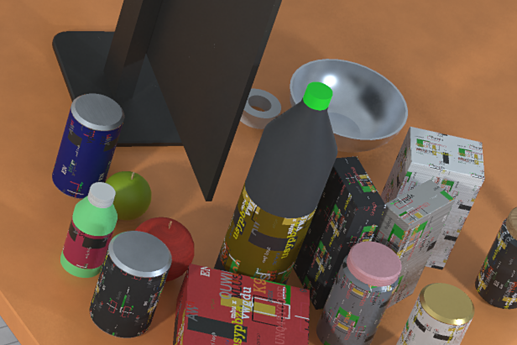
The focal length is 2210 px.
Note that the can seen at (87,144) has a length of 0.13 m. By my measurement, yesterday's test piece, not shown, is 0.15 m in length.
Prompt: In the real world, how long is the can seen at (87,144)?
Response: 0.13 m.

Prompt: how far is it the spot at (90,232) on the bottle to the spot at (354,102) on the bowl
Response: Approximately 0.53 m.

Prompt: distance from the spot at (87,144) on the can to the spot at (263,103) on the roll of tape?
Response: Approximately 0.35 m.

